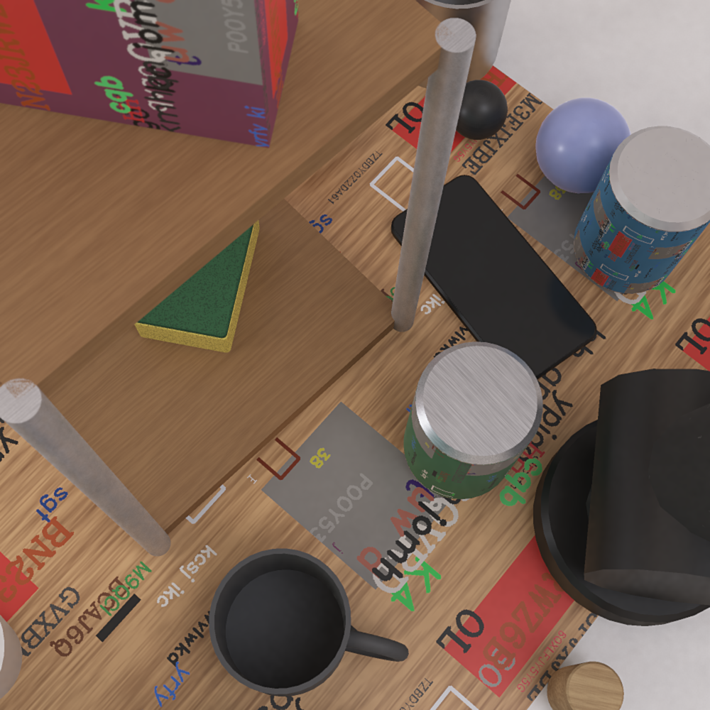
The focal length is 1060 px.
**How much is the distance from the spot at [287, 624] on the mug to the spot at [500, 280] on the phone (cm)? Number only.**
27.6

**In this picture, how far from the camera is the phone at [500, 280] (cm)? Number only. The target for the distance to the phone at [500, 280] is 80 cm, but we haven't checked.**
74.4

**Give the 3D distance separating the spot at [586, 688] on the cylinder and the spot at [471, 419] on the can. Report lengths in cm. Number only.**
16.8

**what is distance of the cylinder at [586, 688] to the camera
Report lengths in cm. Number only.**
60.8

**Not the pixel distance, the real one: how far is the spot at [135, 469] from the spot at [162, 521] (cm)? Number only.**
3.9

